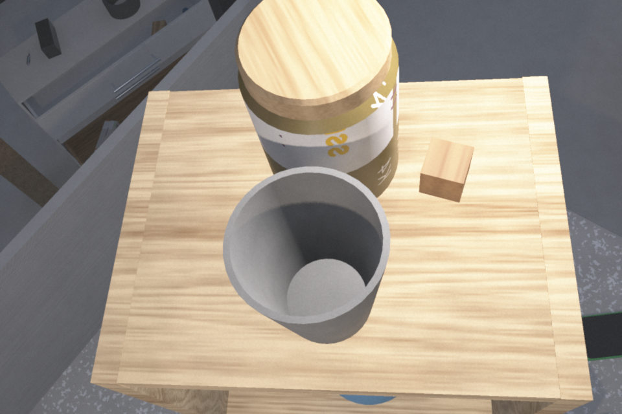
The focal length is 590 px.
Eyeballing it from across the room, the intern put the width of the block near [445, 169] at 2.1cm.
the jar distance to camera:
25cm.
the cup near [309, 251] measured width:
7.1cm.
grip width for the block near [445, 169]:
2.4cm.
